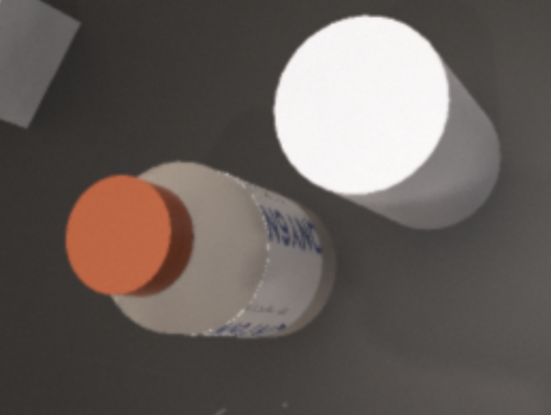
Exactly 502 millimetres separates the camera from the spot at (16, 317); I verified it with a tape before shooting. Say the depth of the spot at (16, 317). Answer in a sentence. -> The spot at (16, 317) sits 502 millimetres from the camera.
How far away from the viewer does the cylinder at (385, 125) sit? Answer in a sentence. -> Along the camera's viewing axis, the cylinder at (385, 125) is 331 millimetres out.
